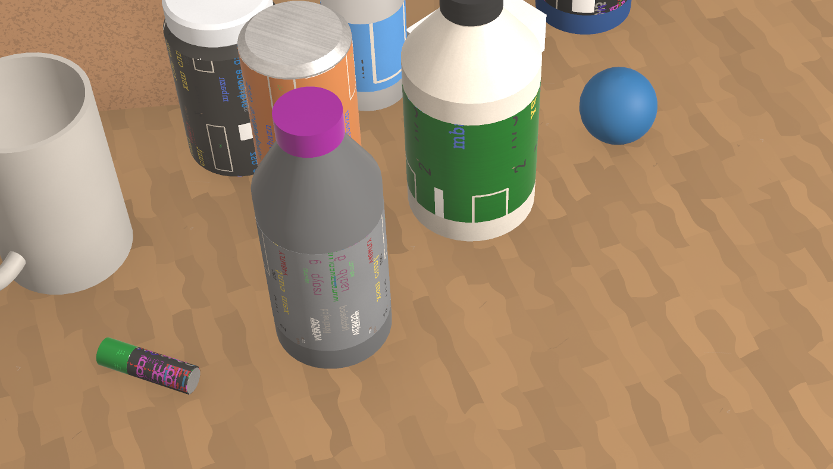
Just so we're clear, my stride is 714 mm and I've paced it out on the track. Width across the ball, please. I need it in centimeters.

4.1 centimetres.

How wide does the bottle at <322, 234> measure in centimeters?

5.7 centimetres.

